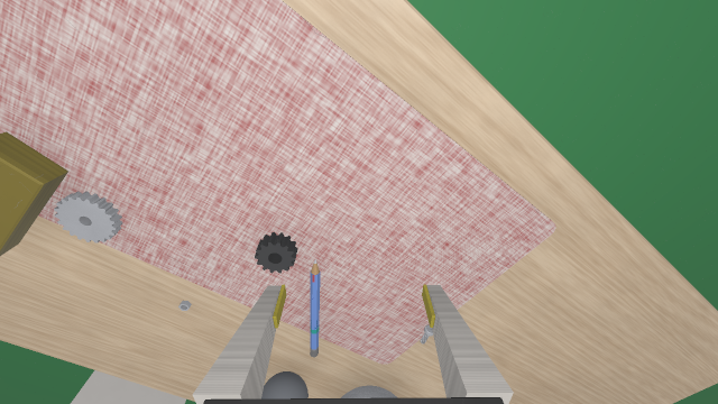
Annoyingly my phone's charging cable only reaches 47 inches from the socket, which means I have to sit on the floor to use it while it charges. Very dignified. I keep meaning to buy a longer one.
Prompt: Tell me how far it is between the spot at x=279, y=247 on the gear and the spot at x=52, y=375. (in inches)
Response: 74

